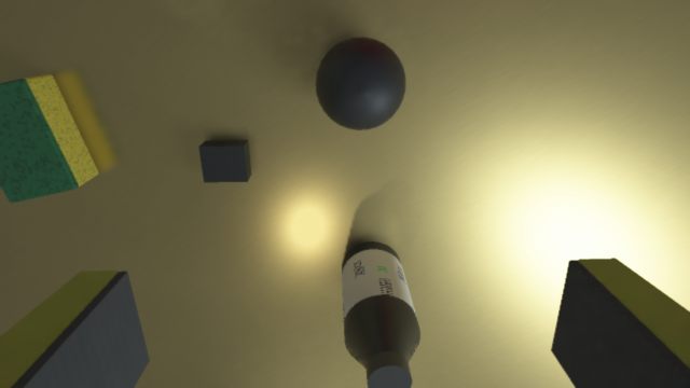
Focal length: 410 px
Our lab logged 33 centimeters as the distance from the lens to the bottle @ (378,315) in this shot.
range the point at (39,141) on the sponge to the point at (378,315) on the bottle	31 centimeters
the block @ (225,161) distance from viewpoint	37 centimeters
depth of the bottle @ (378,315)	33 centimeters
